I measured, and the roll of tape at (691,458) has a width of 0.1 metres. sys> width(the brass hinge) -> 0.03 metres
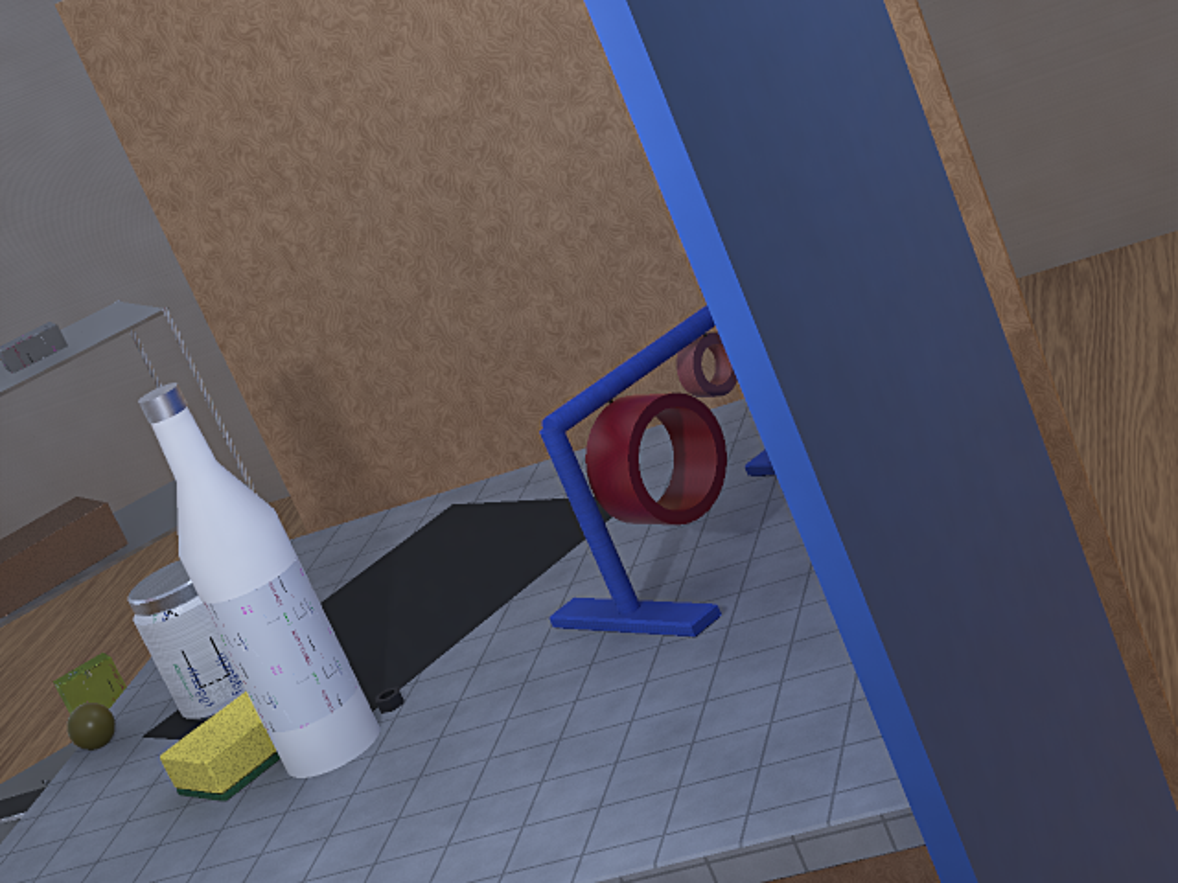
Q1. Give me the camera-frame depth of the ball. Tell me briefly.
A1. 1.71 metres.

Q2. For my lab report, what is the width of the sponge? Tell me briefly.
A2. 0.08 metres wide.

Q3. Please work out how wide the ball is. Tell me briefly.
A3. 0.04 metres wide.

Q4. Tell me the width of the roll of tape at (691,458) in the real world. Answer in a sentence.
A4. I'll go with the given 0.1 metres.

